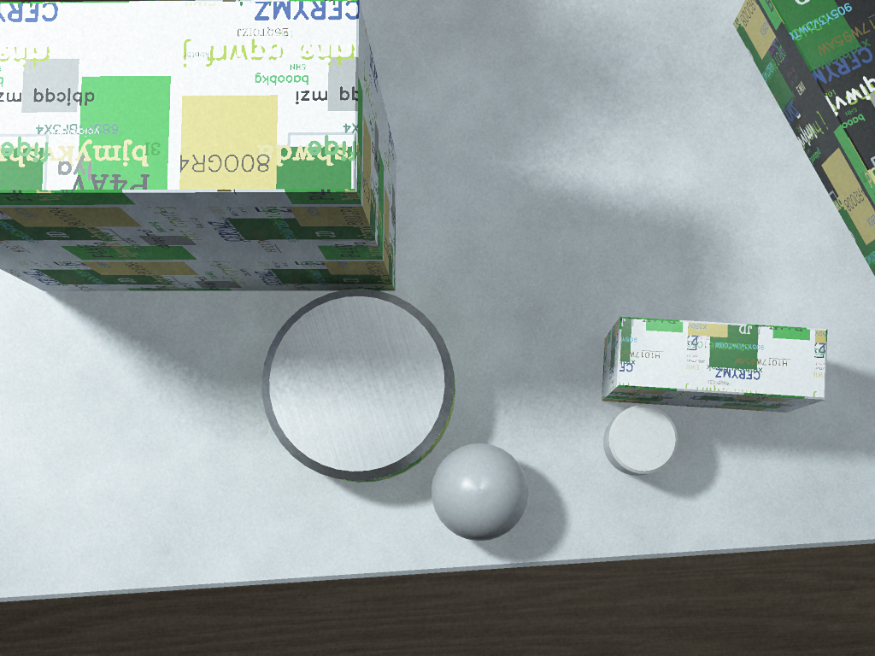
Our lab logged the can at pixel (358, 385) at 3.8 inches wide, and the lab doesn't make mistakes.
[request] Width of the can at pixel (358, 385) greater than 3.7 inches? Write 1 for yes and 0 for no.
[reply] 1
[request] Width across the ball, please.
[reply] ~1.9 inches
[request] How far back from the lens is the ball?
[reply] ~26 inches
